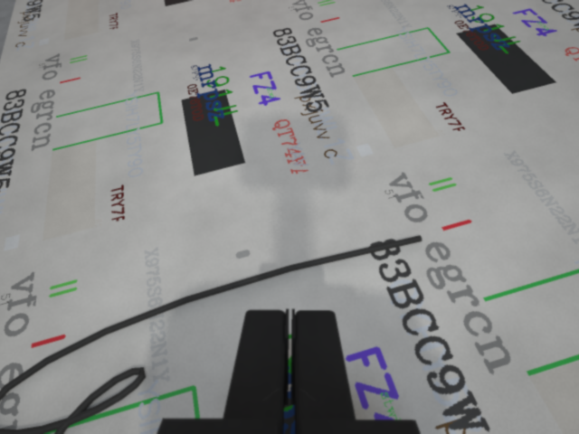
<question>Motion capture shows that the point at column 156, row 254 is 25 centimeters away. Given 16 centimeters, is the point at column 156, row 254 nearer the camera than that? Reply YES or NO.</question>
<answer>NO</answer>
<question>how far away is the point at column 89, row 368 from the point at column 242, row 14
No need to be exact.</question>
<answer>34 centimeters</answer>
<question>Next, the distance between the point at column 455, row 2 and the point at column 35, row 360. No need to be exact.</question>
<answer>44 centimeters</answer>
